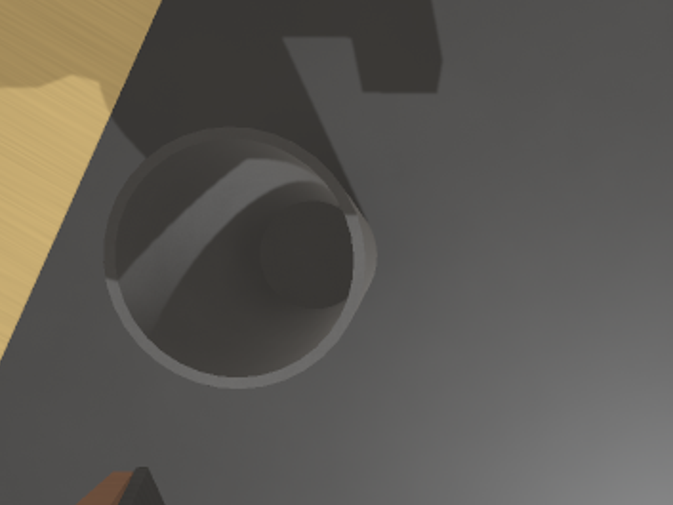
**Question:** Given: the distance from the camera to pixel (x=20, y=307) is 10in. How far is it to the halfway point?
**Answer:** 5in.

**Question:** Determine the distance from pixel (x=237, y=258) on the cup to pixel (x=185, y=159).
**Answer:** Around 2.3in.

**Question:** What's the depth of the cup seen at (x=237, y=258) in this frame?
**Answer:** Around 8.5in.

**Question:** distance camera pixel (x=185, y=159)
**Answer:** Around 6.5in.

